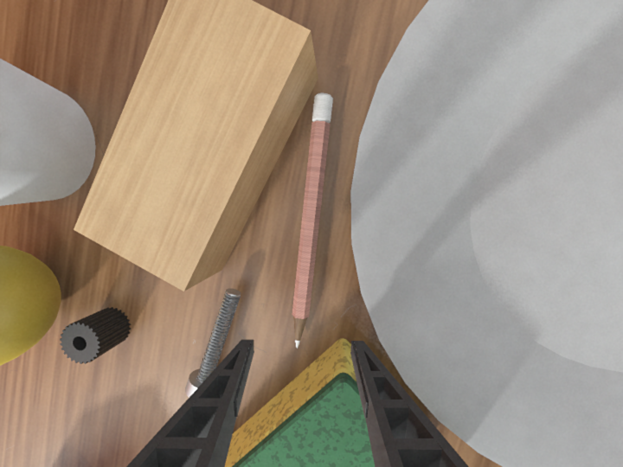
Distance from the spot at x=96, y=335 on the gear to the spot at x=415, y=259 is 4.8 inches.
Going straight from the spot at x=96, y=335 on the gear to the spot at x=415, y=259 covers 4.8 inches.
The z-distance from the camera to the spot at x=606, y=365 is 4.2 inches.
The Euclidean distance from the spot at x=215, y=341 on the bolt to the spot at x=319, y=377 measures 1.7 inches.
